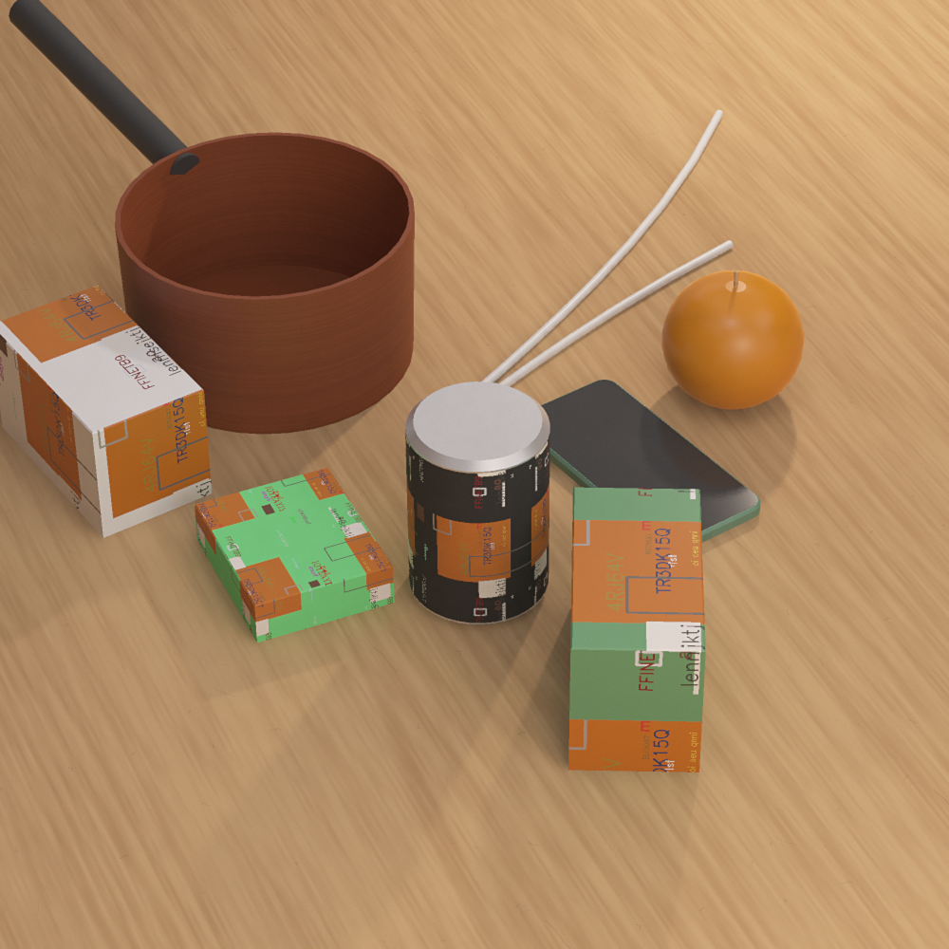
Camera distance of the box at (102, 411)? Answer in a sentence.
The z-distance from the camera to the box at (102, 411) is 1.65 m.

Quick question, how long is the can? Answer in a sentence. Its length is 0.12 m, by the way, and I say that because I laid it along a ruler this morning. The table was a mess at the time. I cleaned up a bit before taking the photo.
The overall length of the can works out to 0.12 m.

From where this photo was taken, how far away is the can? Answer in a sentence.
In camera coordinates, the can has a depth of 1.48 m.

